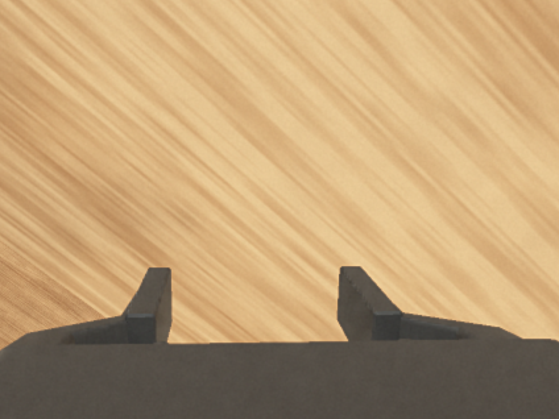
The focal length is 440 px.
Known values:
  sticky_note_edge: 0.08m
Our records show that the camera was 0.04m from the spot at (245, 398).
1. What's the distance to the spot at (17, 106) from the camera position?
0.16m
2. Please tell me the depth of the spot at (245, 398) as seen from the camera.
0.04m
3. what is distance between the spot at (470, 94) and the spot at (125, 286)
0.15m
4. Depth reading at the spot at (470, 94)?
0.15m
